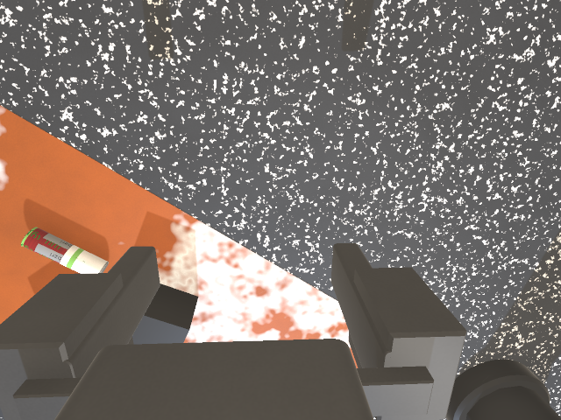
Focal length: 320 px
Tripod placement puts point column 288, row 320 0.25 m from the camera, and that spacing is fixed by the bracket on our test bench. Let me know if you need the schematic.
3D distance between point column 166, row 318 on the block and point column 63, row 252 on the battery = 0.077 m.
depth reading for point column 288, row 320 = 0.25 m.
